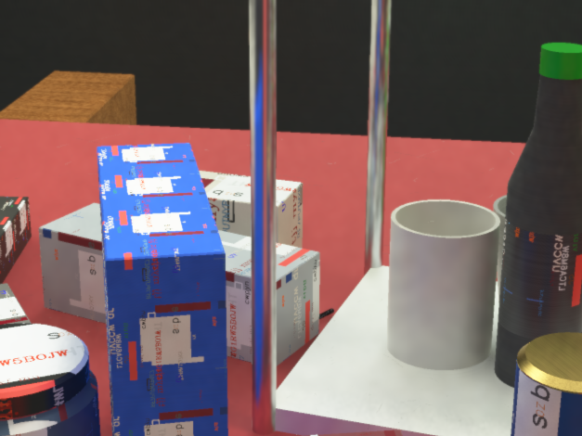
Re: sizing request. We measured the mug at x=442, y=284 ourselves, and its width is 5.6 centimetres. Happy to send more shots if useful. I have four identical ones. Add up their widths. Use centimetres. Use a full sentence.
That would be 22.4 centimetres.
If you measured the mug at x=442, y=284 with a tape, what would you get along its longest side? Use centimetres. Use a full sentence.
The longest visible dimension of the mug at x=442, y=284 is 9.4 centimetres.
